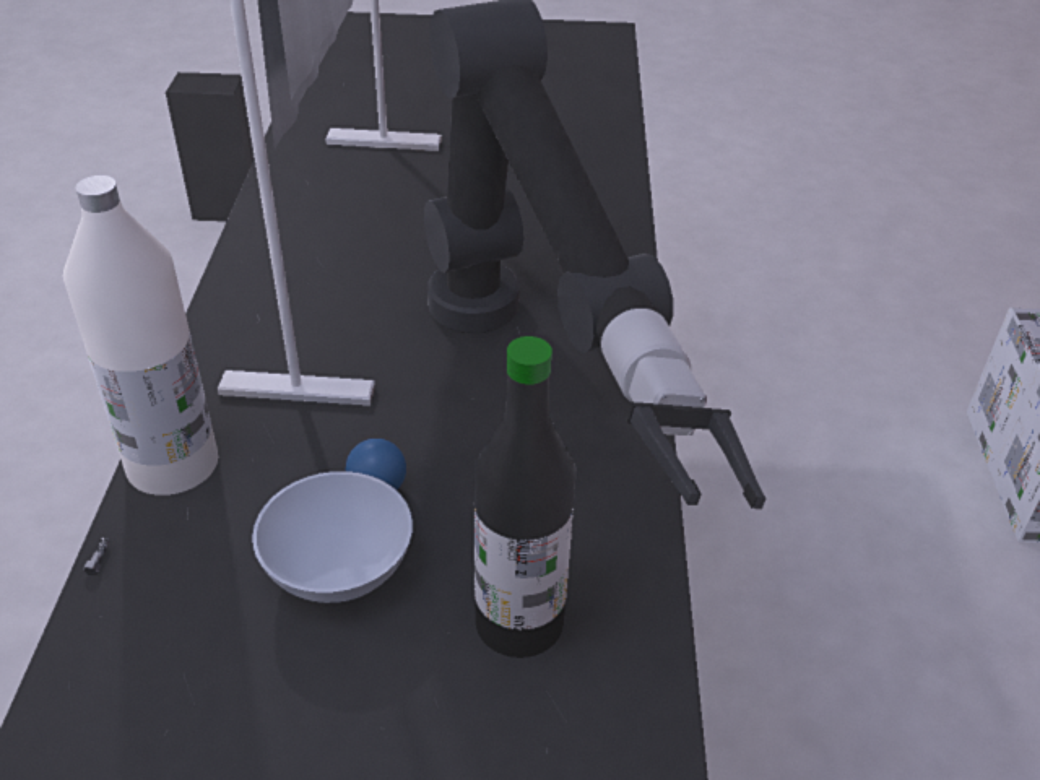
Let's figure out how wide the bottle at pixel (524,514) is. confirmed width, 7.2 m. 7.2 m can't be right. It looks like about 7.2 cm.
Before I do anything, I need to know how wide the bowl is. Around 12.6 cm.
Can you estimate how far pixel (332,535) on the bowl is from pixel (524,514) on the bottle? Around 27.4 cm.
